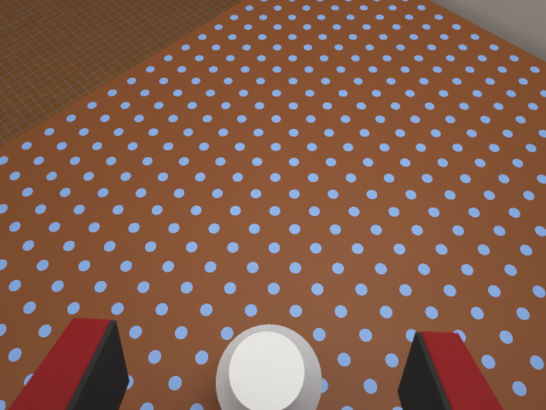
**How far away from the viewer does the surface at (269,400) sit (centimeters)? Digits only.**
15

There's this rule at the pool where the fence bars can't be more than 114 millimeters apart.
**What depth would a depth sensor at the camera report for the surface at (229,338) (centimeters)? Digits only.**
28.5

